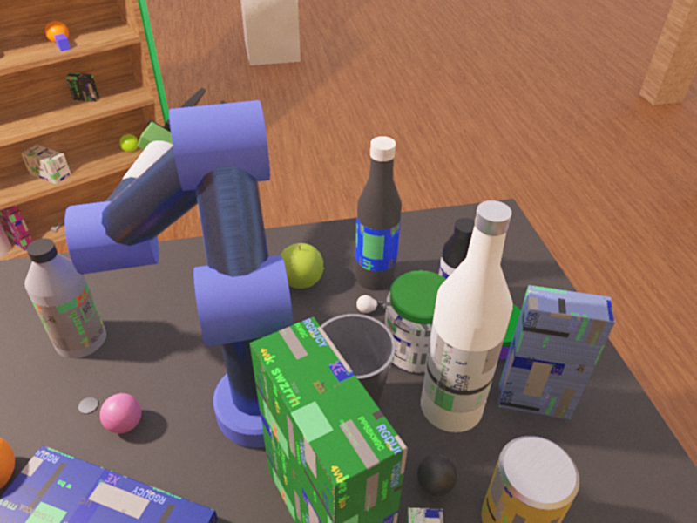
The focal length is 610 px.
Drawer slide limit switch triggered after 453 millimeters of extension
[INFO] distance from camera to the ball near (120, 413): 687 millimeters
